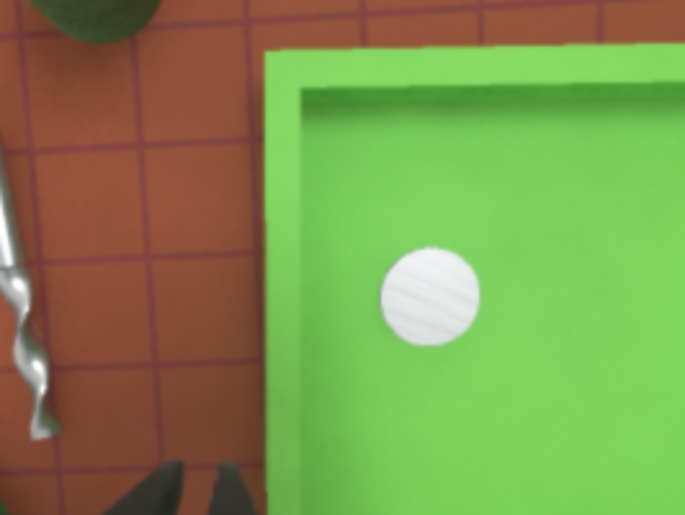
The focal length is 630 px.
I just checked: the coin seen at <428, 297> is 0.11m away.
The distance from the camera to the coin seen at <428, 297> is 0.11m.
